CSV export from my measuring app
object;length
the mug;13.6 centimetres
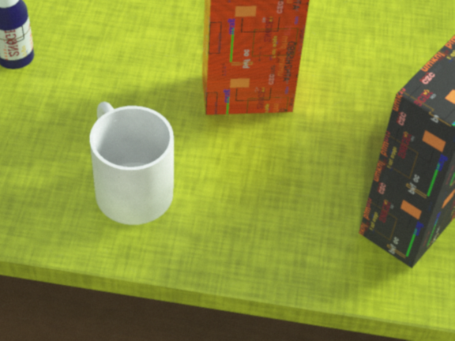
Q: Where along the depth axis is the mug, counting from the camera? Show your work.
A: Physical size ≈ 13.6 cm (as stated)
Opposite edges: (130, 224), (132, 106)
Size in the image = √((132 − 130)² + (224 − 106)²) = 118 px
Focal length ≈ 960 px
Depth = focal length × physical size ÷ size in the image = 960 × 13.6 ÷ 118 = 110.6 cm
